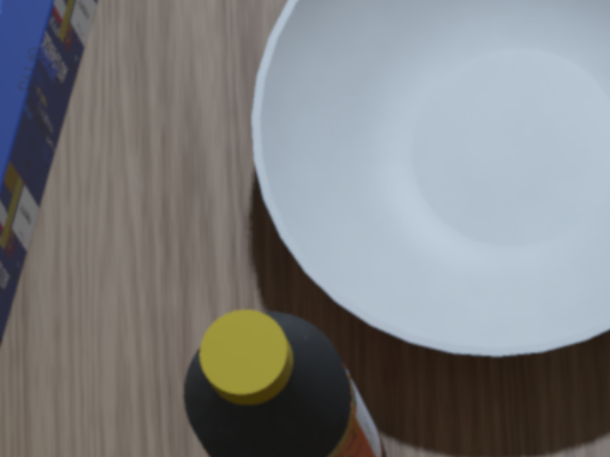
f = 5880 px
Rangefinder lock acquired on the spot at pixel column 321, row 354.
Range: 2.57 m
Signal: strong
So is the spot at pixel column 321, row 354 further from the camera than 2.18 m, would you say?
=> yes
